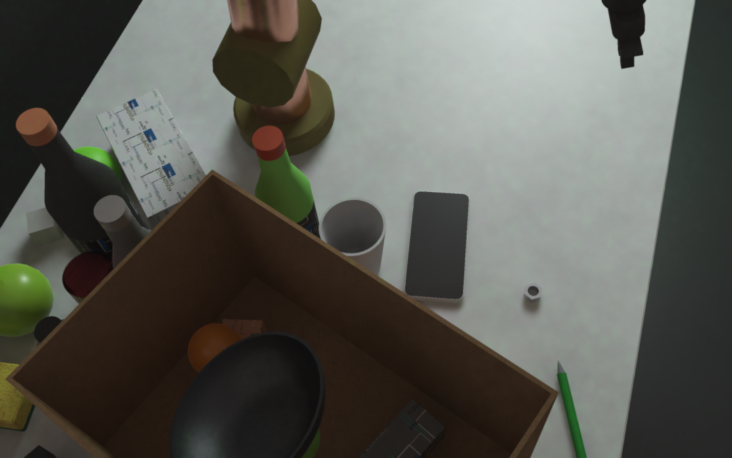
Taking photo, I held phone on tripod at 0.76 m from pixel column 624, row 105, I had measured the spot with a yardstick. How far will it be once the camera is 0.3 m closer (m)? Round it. 0.46 m
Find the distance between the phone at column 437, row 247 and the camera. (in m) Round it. Approximately 0.69 m
